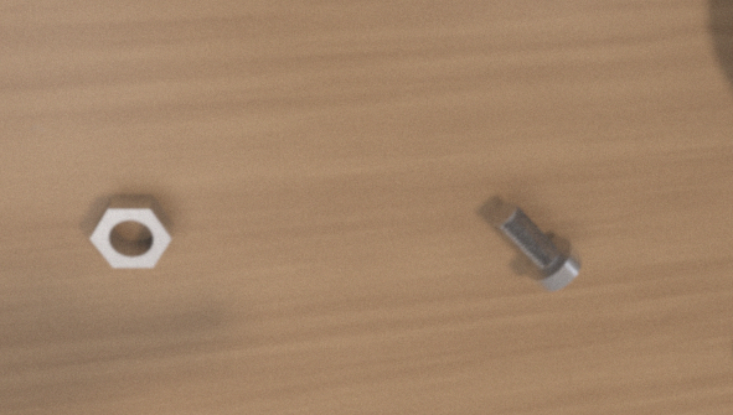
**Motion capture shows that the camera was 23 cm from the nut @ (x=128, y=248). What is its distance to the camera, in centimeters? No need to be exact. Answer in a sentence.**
The camera is separated from the nut @ (x=128, y=248) by 23 cm.

